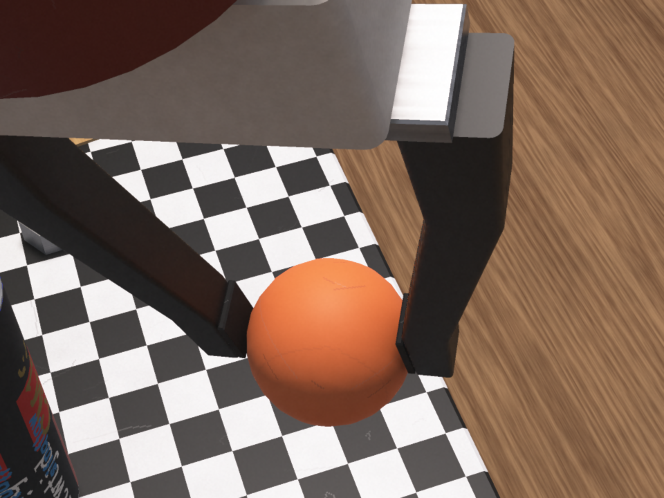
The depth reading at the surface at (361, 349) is 28 cm.
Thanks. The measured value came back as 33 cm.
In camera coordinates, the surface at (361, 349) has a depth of 33 cm.
